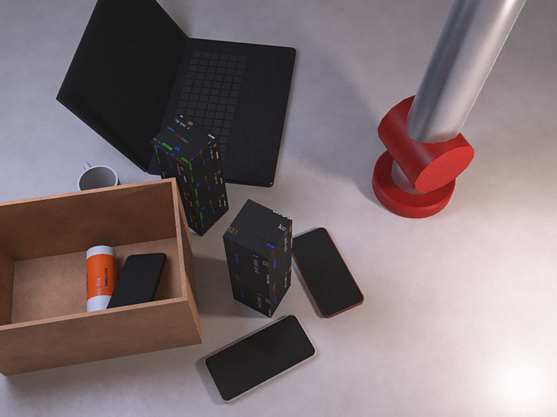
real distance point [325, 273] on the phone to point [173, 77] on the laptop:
51.3 centimetres
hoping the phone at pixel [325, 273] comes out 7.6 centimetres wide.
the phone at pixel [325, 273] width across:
7.3 centimetres
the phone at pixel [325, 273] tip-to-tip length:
15.1 centimetres
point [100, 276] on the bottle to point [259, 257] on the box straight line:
30.1 centimetres
